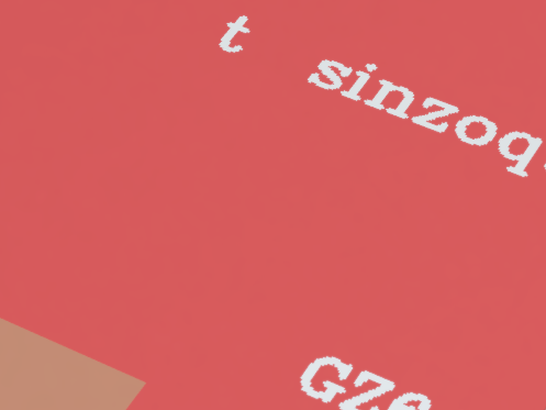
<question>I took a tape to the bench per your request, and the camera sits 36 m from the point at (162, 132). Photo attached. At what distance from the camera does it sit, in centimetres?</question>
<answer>Roughly 36.1 cm. The 36 m figure must have the wrong number or unit.</answer>
